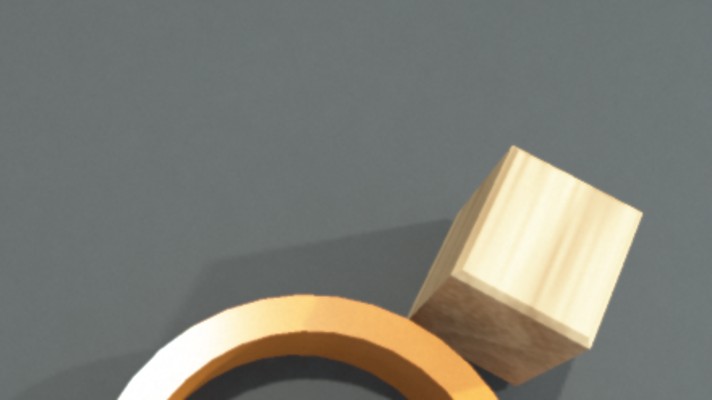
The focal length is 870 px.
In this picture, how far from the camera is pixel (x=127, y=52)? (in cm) About 22.5 cm from the camera.
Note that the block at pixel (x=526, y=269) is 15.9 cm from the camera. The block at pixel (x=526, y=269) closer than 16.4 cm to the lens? yes
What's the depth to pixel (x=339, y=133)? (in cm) 20.8 cm.
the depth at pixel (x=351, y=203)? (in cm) That's 20.2 cm.
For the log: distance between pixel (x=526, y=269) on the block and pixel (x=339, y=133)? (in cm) It comes to 6.6 cm.
